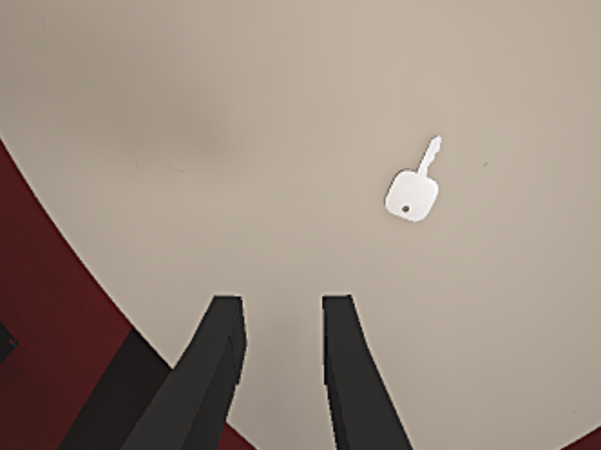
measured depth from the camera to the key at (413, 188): 0.215 m
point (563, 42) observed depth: 0.18 m
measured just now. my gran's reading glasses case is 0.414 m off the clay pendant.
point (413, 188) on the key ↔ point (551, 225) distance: 0.095 m
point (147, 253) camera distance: 0.243 m
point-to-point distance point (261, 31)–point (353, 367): 0.162 m
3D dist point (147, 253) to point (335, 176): 0.123 m
